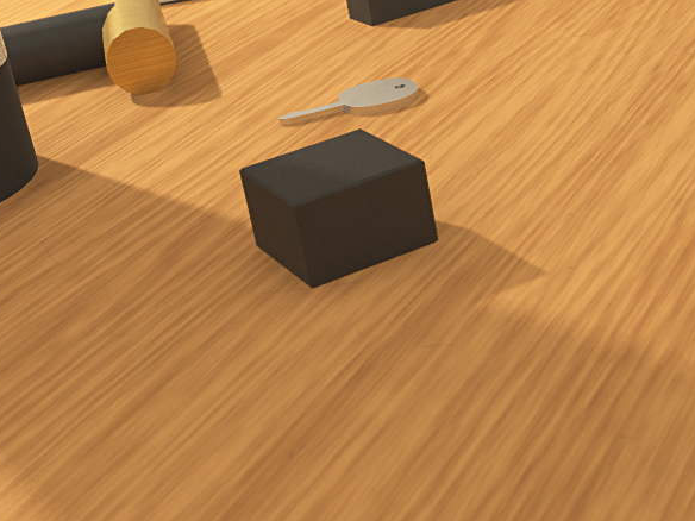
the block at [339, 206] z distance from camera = 37.2 centimetres
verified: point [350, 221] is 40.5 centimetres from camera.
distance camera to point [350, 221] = 40.5 centimetres
